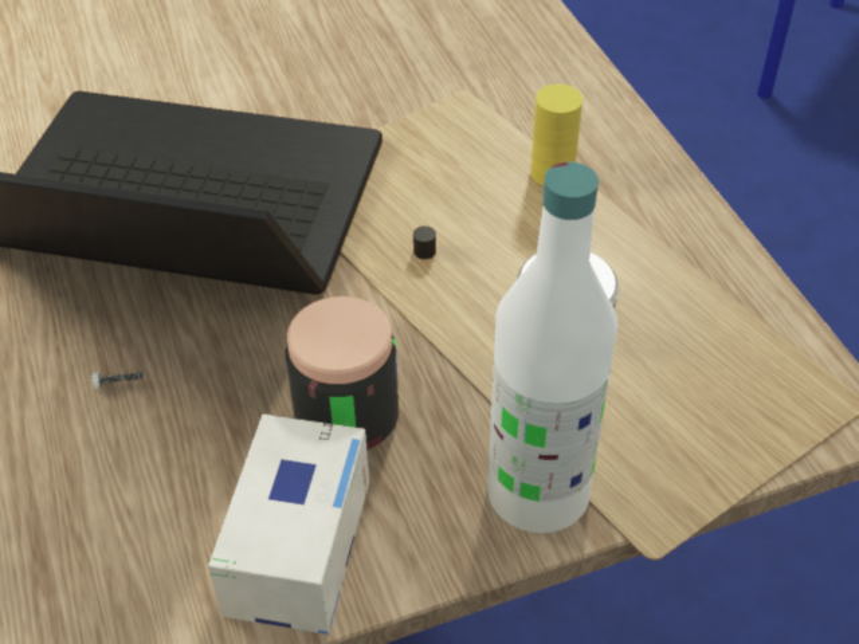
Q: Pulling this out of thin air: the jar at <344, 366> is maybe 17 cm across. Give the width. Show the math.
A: Distance ≈ 85.3 cm
Edge pixels: (288, 375), (395, 371)
Apparent size = sqrt((395 - 288)^2 + (375 - 371)^2) = 107 px
Focal length ≈ 1170 px
True size = distance * apparent size / focal length = 85.3 * 107 / 1170 = 7.8 cm
